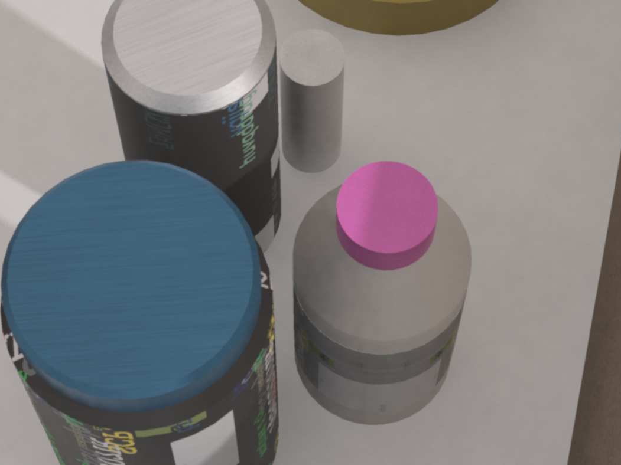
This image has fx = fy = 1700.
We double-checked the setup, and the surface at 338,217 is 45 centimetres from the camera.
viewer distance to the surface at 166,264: 42 centimetres.
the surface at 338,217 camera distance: 45 centimetres.
